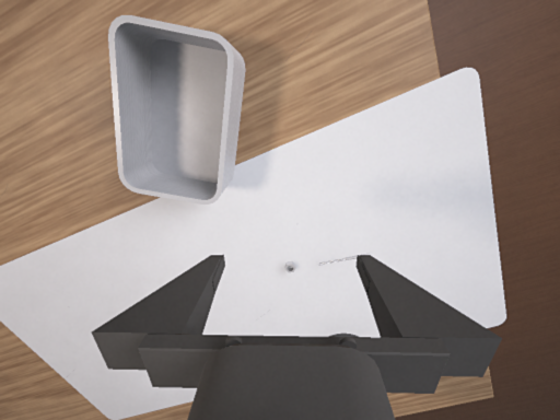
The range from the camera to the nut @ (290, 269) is 330 mm.
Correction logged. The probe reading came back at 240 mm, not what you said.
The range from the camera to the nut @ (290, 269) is 240 mm.
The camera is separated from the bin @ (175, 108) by 188 mm.
